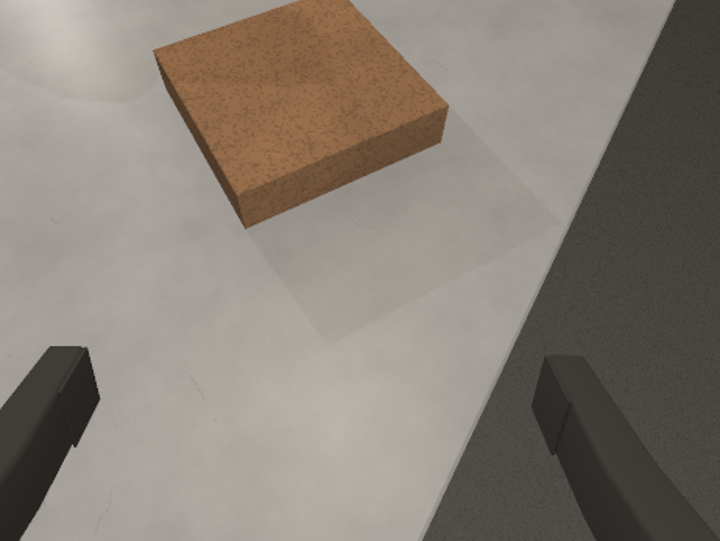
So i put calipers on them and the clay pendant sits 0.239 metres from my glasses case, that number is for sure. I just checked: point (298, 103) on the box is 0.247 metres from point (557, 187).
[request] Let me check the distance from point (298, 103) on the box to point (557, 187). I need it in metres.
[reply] 0.247 metres
